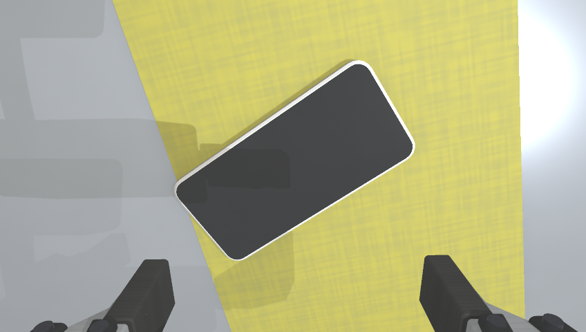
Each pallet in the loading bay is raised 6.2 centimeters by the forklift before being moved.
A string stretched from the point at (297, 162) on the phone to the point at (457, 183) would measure 11.1 centimeters.
